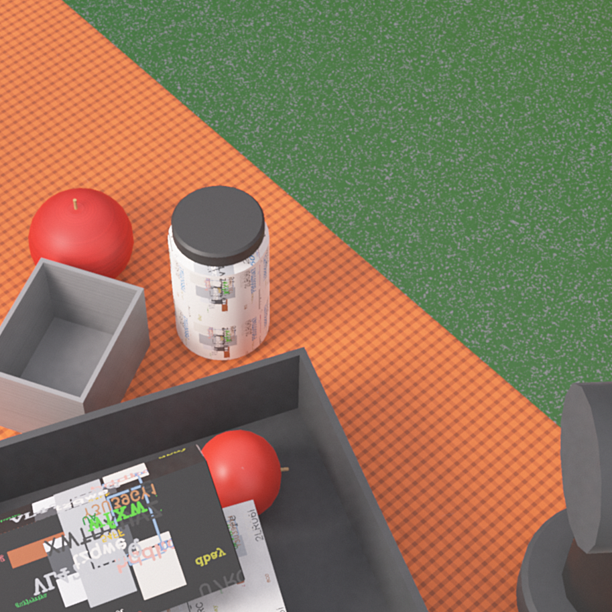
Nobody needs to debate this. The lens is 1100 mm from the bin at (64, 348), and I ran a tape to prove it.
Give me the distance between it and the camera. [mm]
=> 1100 mm.
